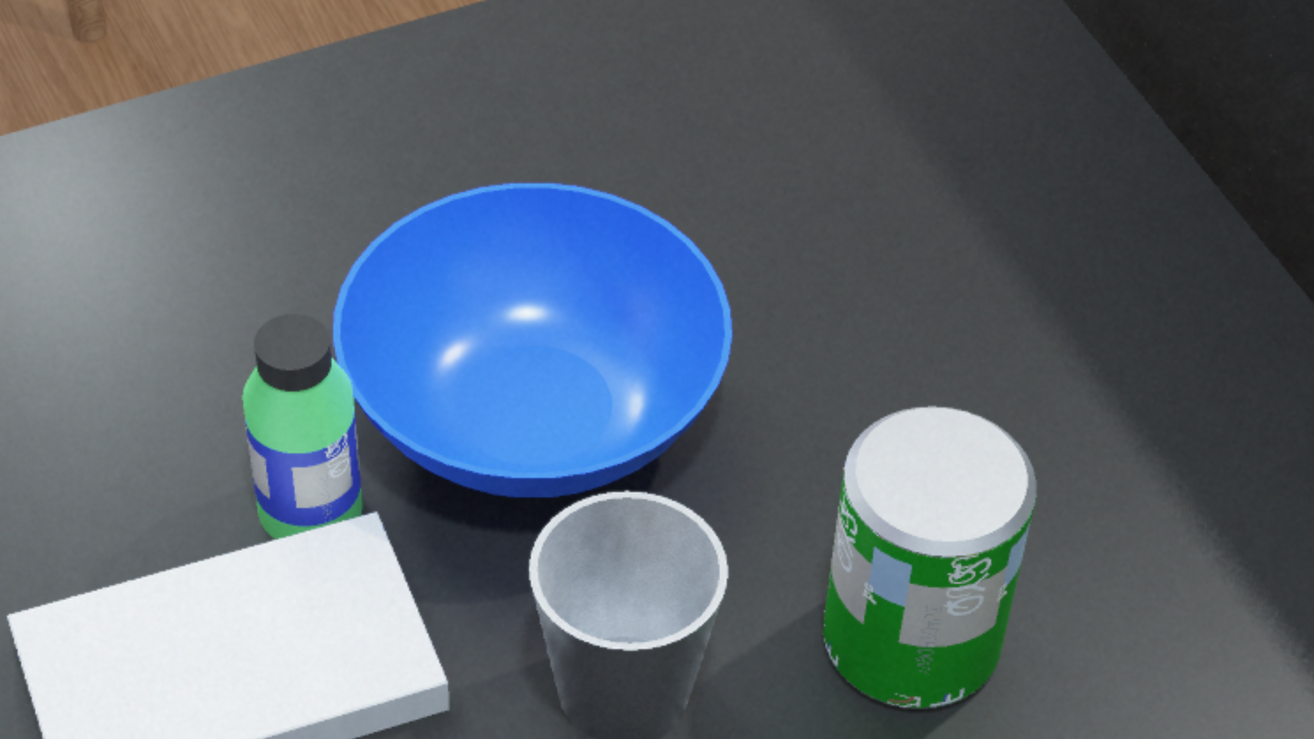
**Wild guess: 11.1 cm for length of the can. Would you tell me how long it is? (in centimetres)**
12.4

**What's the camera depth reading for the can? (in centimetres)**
101.4

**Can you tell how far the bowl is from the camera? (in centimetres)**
121.1

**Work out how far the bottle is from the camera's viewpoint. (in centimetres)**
108.1

